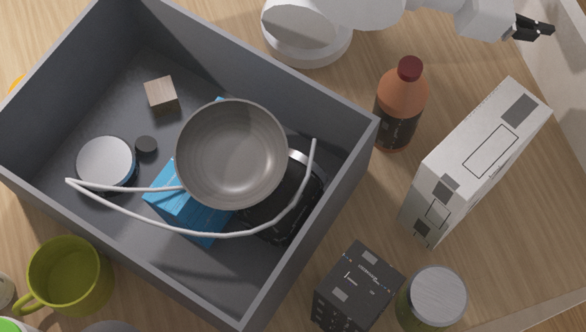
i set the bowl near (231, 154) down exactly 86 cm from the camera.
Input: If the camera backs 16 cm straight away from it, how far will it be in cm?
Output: 102 cm
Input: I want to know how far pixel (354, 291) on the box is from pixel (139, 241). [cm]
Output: about 35 cm
